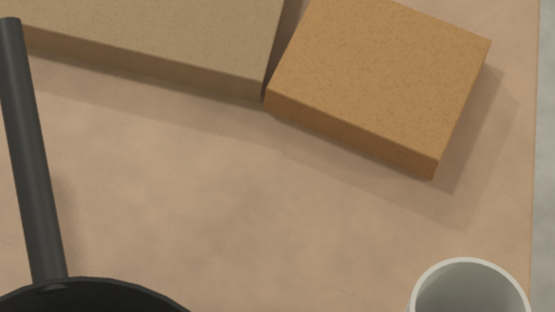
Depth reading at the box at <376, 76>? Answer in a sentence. The camera sees the box at <376, 76> at a depth of 116.9 centimetres.
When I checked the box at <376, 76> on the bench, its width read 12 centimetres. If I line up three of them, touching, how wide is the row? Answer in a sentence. It works out to 36 centimetres.
